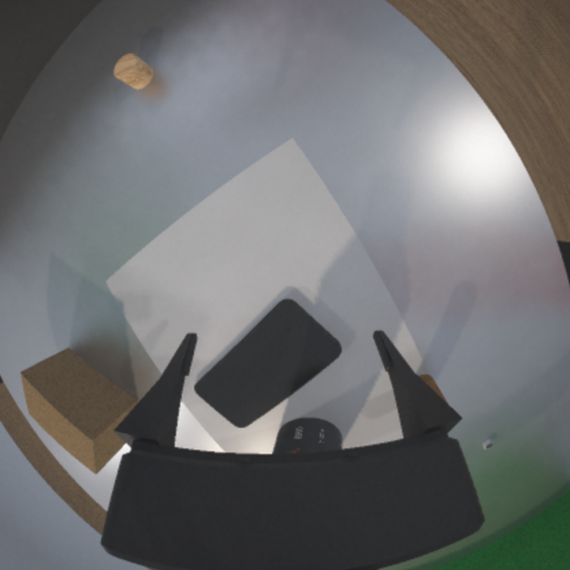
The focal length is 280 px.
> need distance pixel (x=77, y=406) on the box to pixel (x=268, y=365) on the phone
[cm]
22.4
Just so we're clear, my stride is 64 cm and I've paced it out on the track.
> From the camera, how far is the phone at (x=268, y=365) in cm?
23.8
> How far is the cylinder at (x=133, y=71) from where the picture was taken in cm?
17.3
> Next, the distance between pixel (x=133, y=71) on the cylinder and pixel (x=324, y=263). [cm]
25.1
